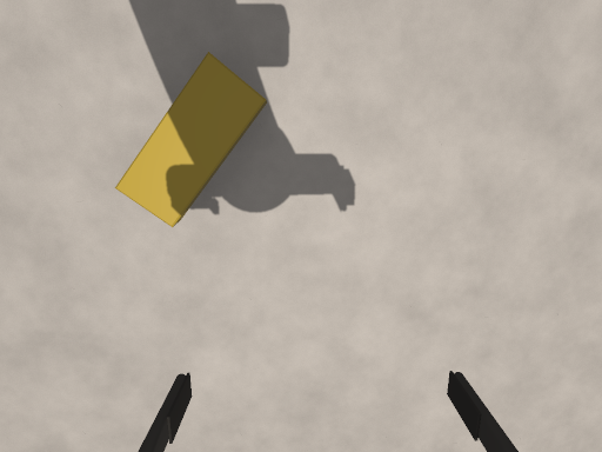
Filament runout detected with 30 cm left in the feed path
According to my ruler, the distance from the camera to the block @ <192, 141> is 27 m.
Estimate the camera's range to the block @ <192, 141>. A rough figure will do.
I think there's been a mix-up: it looks like 27 cm, not 27 m.
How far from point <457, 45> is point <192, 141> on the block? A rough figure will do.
Somewhere around 24 cm.
